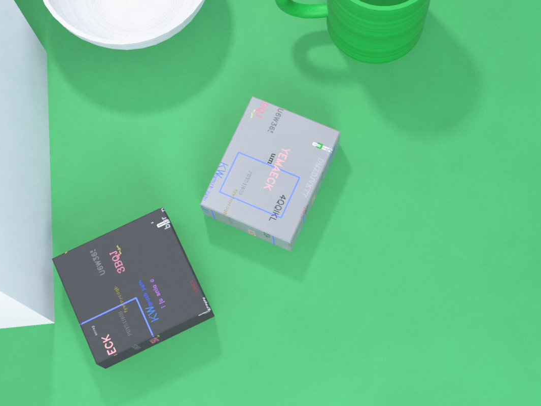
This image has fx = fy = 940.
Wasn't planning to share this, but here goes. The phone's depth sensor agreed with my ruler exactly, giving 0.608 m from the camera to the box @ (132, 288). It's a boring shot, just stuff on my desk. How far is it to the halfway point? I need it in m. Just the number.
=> 0.304
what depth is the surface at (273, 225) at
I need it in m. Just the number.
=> 0.62
